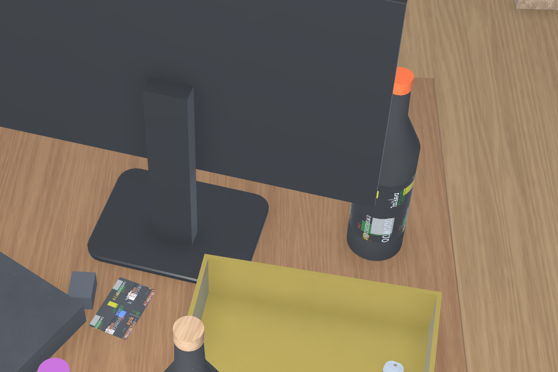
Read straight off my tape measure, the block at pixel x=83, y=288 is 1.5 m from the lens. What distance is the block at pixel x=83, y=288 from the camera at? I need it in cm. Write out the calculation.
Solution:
Distance from the camera ≈ 150.0 cm (from the question)
Answer: 150.0 cm
